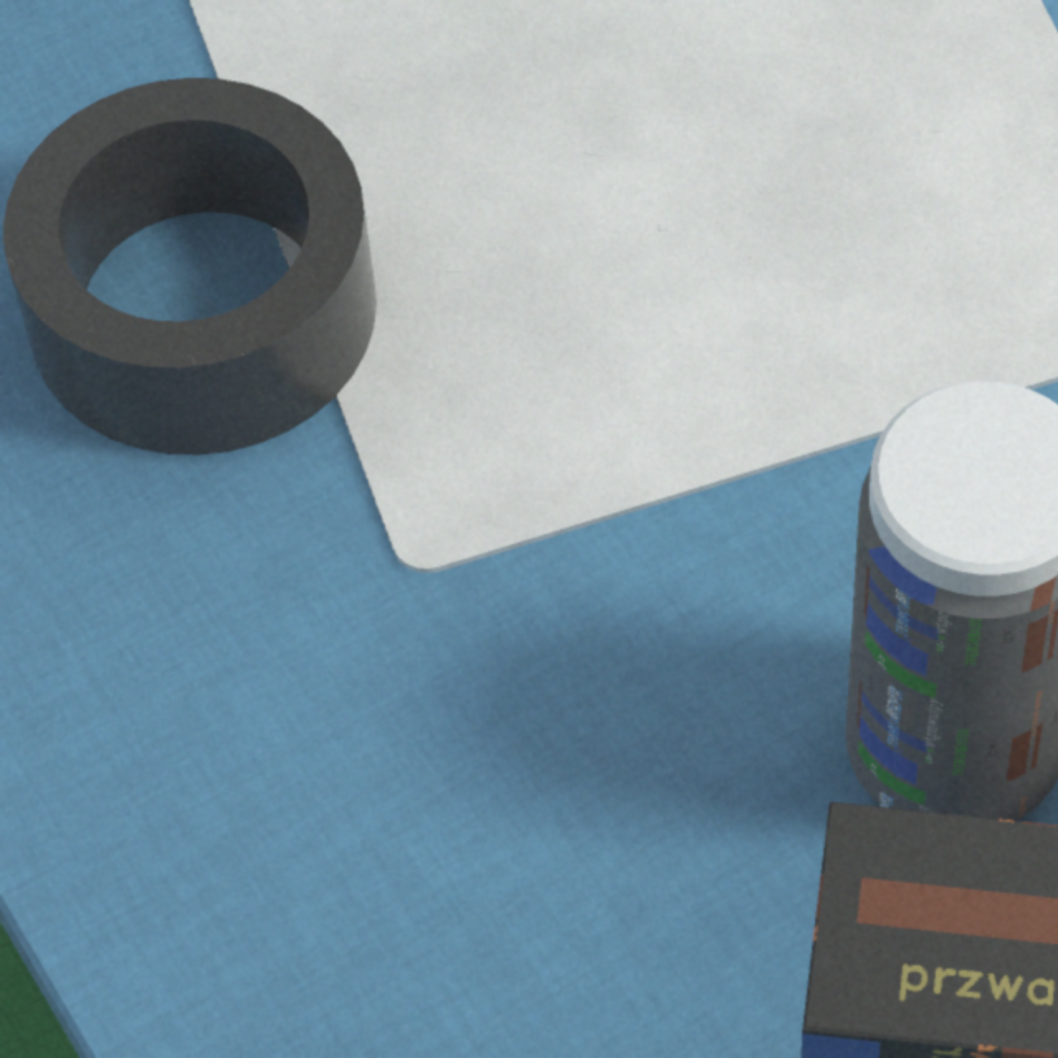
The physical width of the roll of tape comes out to 106 mm.
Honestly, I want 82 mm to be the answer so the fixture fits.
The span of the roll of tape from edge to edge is 106 mm.
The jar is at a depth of 966 mm.
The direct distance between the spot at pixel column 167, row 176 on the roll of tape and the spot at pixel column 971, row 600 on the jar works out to 343 mm.
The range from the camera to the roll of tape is 1170 mm.
